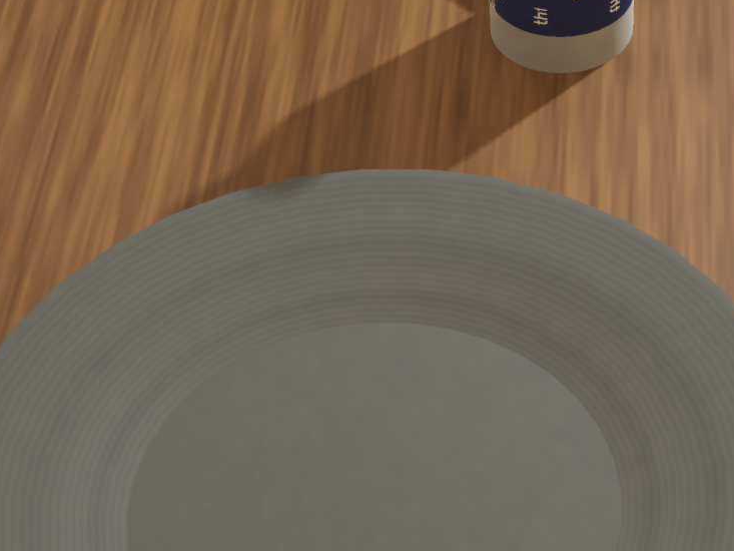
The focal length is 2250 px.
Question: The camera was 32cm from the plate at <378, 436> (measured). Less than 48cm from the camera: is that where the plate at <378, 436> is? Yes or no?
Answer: yes

